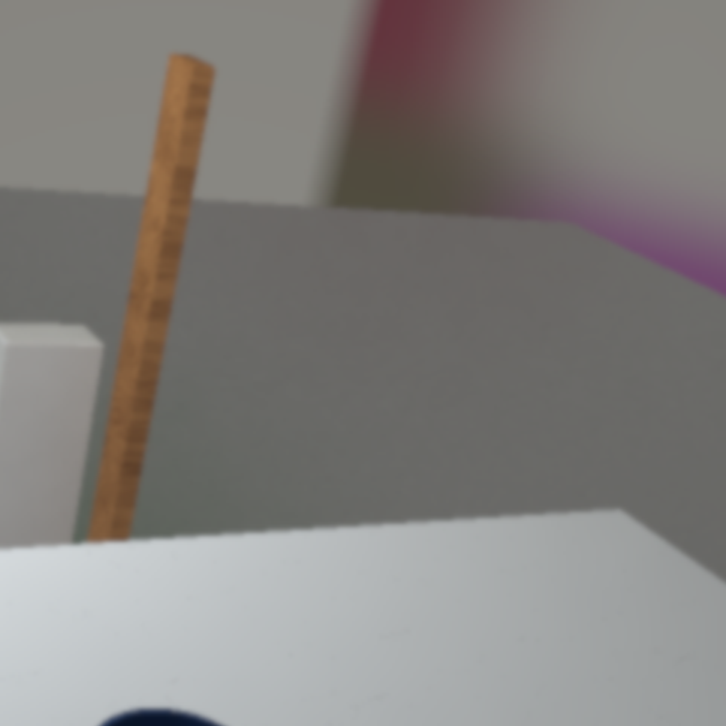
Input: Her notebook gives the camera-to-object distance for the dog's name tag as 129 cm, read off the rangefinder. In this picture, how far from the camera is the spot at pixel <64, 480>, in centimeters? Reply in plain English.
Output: Around 209 cm.
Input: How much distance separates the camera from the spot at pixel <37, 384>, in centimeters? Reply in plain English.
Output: Somewhere near 200 cm.
